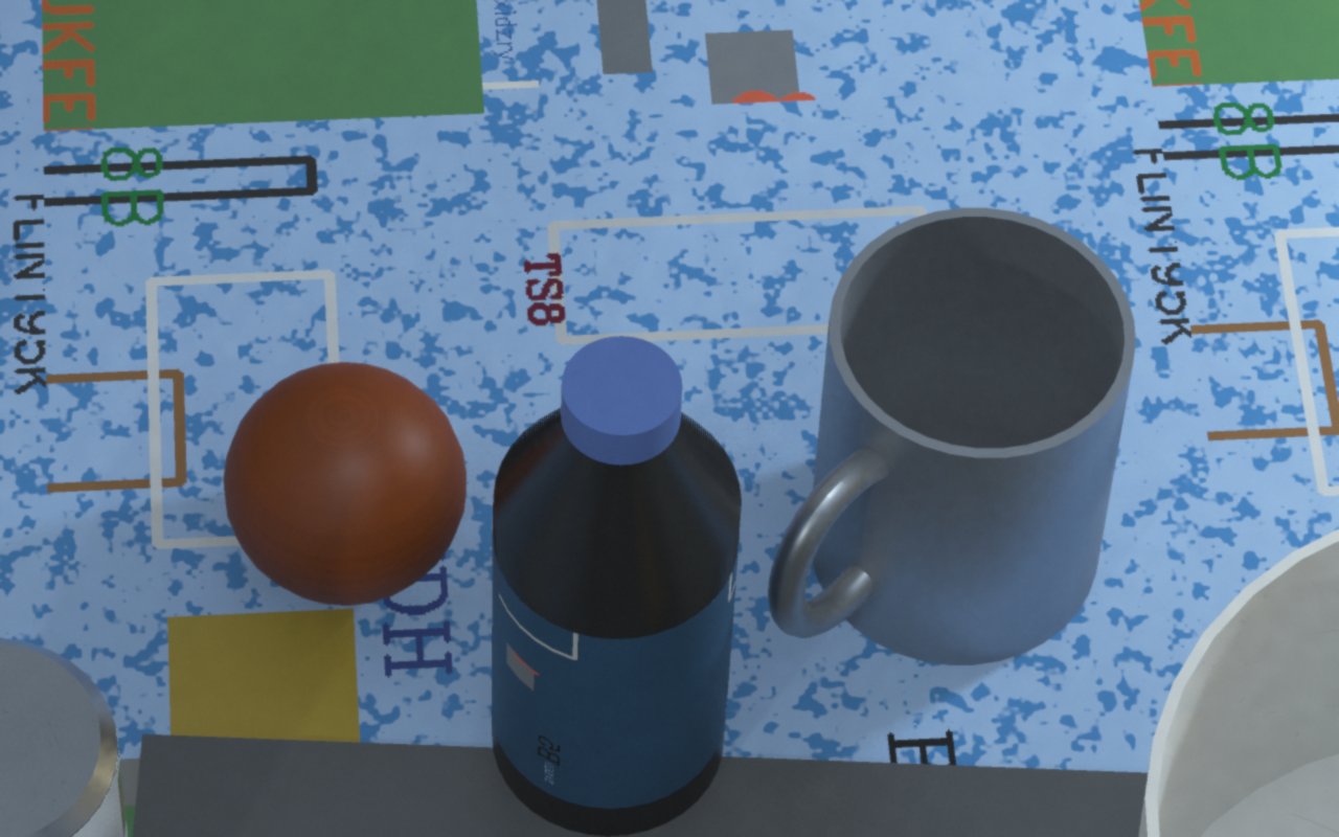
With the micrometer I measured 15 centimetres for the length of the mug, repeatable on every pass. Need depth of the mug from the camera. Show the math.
Real size ≈ 15.0 cm (as stated)
Edges: (916, 659), (1002, 211)
Size in pixels = √((1002 - 916)² + (659 - 211)²) = 456 px
Focal length ≈ 5370 px
Depth = focal length · real size / size in pixels = 5370 · 15.0 / 456 = 176.6 cm
